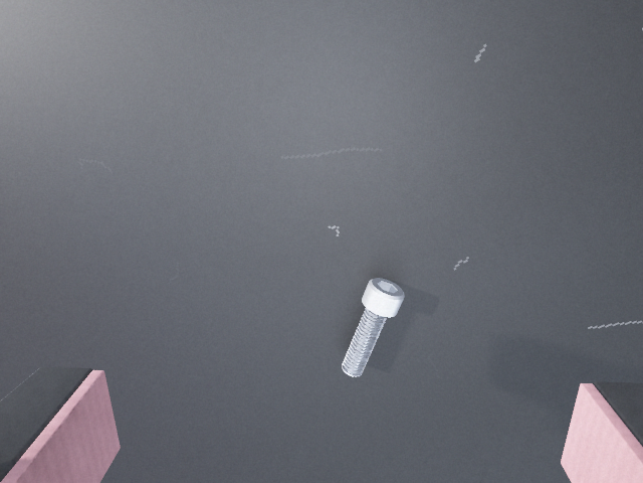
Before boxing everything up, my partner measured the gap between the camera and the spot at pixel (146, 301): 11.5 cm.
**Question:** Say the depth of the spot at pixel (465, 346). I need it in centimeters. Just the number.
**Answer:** 11.5

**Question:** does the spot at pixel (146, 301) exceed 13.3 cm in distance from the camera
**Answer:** no

